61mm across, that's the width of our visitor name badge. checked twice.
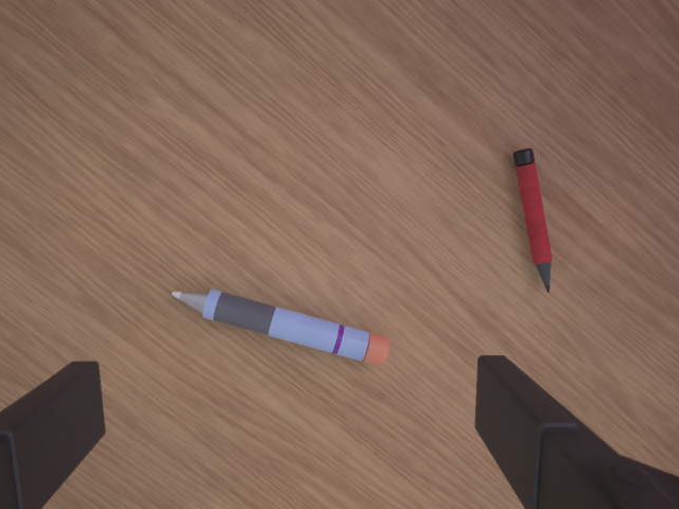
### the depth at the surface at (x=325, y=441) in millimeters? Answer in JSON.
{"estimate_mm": 291}

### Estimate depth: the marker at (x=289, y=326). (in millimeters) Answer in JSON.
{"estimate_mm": 260}

